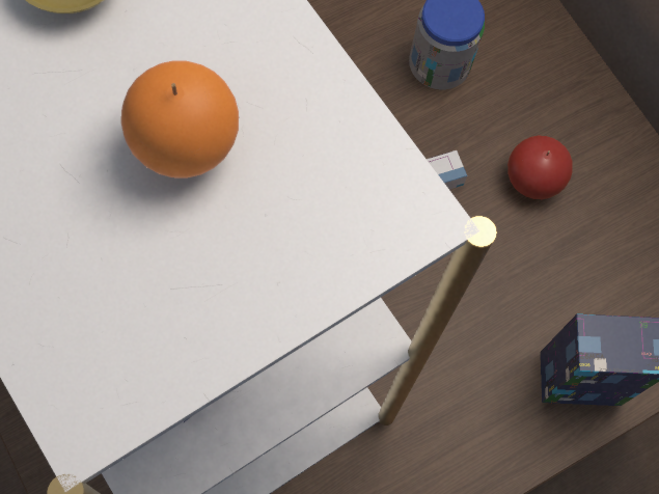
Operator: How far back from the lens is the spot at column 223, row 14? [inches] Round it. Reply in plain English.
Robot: The spot at column 223, row 14 is at a depth of 28 inches.
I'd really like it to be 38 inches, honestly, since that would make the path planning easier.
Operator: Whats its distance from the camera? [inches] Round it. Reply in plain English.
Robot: In camera coordinates, the spot at column 223, row 14 has a depth of 28 inches.
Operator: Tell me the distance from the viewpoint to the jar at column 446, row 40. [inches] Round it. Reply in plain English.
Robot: The z-distance from the camera to the jar at column 446, row 40 is 51 inches.
